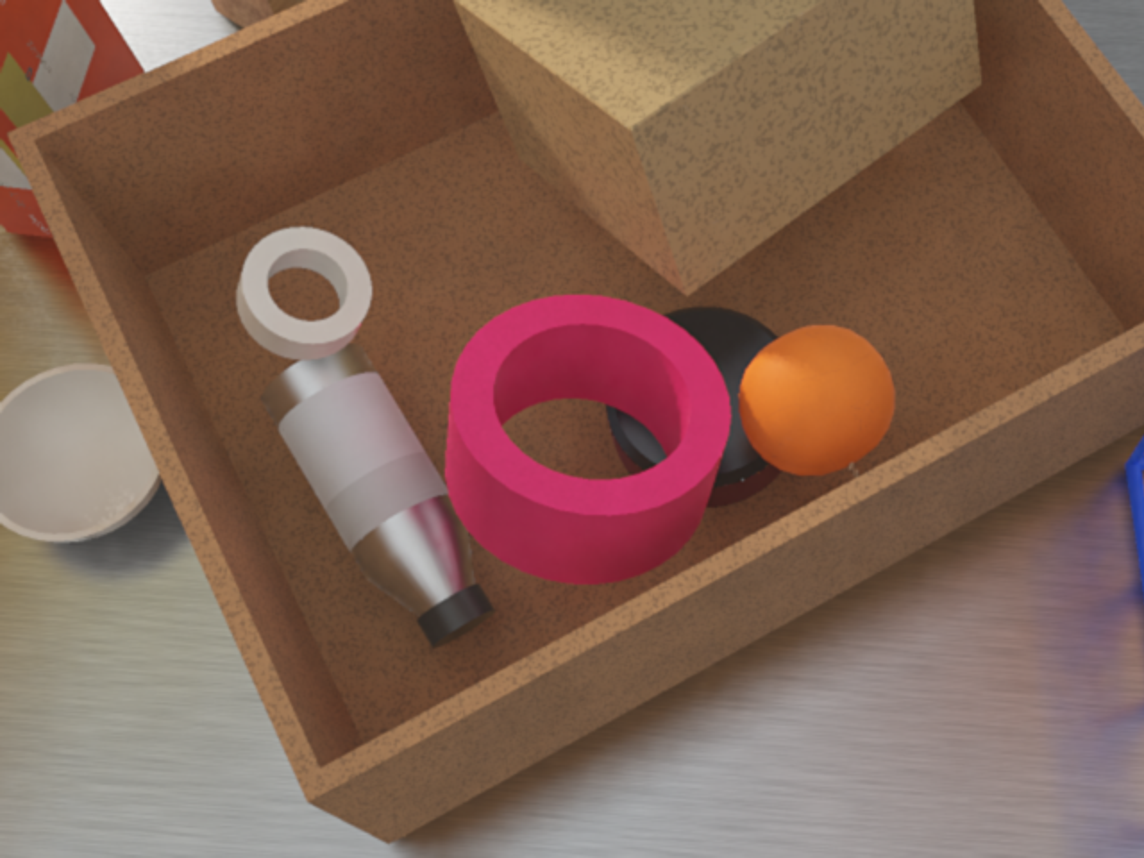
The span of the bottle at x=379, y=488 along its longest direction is 13 cm.
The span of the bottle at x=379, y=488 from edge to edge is 4.6 cm.
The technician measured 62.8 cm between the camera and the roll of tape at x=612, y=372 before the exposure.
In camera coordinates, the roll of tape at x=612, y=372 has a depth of 62.8 cm.
